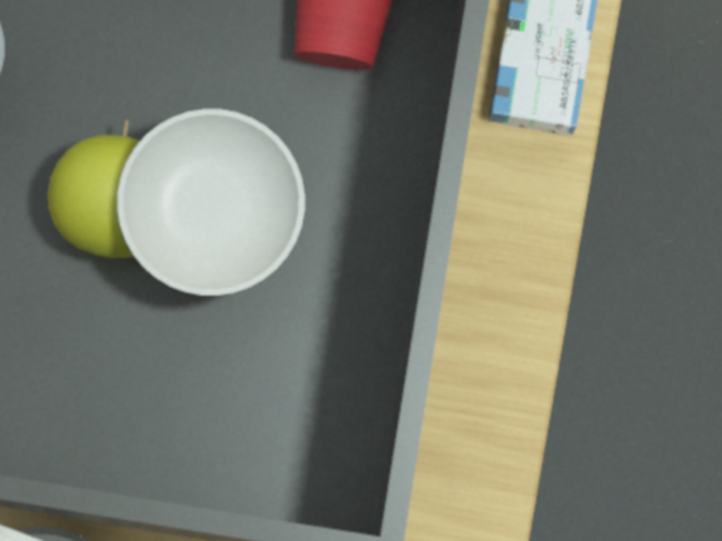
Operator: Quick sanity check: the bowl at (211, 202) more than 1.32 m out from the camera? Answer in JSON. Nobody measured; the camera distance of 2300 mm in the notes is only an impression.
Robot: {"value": true}
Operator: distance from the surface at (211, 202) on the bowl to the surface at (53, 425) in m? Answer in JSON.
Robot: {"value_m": 0.17}
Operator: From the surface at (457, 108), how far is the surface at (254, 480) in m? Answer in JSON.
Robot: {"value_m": 0.31}
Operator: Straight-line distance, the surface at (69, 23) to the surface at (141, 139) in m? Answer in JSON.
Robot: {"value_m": 0.08}
